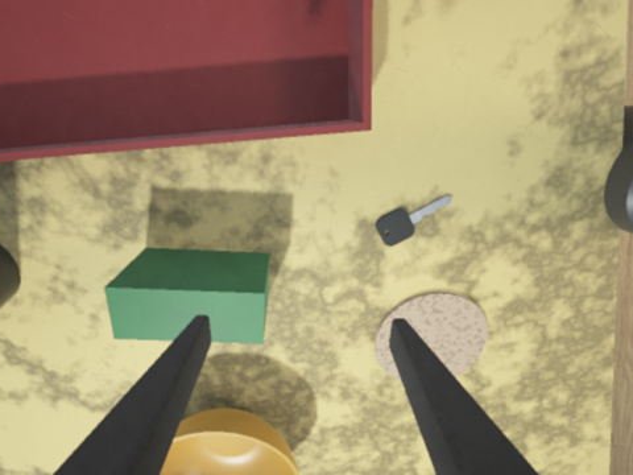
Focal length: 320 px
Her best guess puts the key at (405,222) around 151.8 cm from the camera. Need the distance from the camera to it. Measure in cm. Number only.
23.6
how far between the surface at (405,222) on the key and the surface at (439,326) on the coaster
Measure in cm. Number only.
9.8
